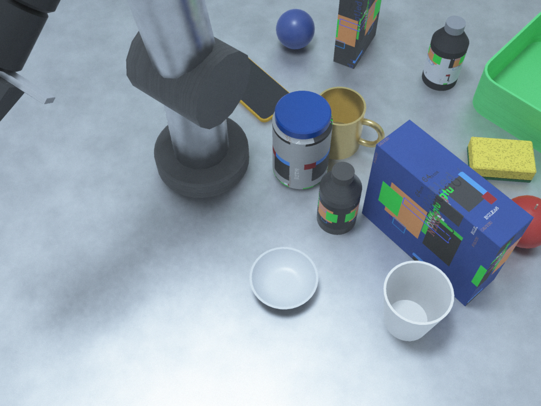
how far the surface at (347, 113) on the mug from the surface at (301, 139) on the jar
~17.2cm

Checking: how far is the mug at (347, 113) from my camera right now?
102.4cm, roughly.

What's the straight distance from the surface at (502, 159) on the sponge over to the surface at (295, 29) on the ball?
Roughly 39.3cm in a straight line.

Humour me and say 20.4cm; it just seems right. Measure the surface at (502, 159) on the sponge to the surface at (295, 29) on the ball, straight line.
Around 39.3cm, point to point.

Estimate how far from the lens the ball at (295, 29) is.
I'd say 108.8cm.

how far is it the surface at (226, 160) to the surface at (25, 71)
Approximately 41.5cm.

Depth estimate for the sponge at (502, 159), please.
Somewhere near 97.7cm.

